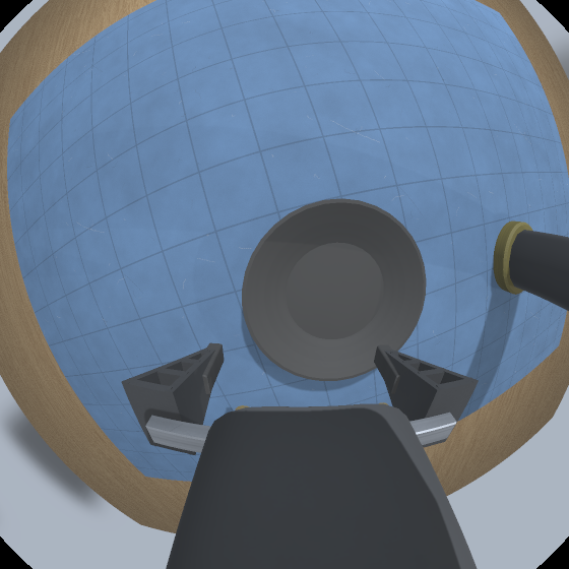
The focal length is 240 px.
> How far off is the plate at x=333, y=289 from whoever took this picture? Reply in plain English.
It's roughly 8in from the lens.
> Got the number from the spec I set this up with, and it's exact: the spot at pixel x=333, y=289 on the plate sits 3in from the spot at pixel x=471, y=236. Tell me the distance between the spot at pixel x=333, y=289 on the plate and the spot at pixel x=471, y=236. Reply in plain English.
3in
